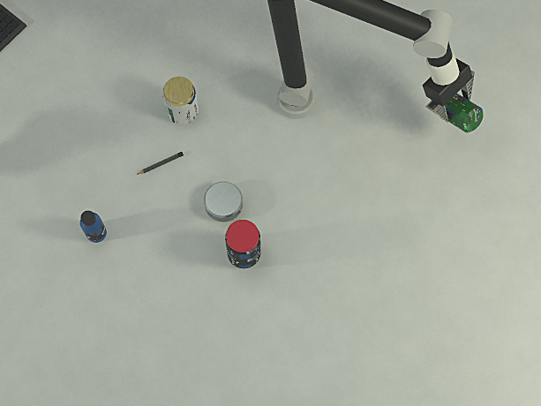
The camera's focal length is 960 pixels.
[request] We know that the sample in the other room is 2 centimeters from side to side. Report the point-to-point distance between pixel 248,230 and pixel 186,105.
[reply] Somewhere around 33 centimeters.
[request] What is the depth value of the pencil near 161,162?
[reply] Somewhere near 214 centimeters.
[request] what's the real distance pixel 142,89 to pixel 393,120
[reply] It's about 58 centimeters.
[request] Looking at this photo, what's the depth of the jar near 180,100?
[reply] 208 centimeters, roughly.
